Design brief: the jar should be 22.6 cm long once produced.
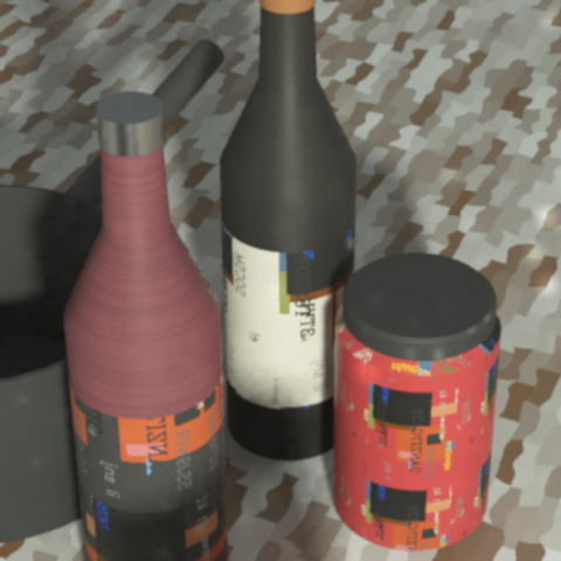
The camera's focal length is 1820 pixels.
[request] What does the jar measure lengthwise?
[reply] 16.7 cm
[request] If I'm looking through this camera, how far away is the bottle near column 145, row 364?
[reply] 85.8 cm
